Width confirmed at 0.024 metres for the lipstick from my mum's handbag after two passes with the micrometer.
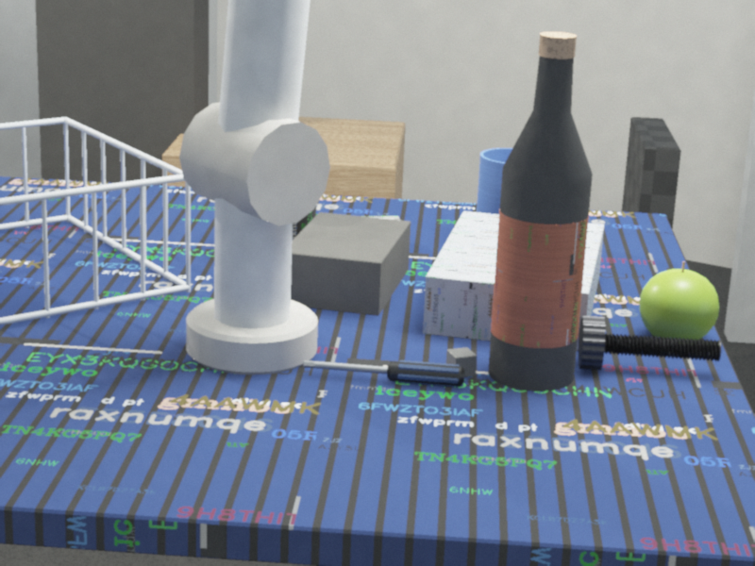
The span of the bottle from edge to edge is 0.07 metres.
